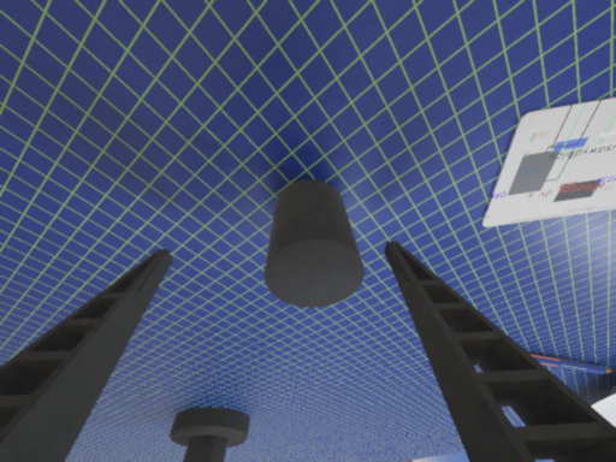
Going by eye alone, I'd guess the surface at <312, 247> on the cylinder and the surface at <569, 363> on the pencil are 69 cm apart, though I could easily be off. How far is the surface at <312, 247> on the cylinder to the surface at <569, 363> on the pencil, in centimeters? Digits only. 30
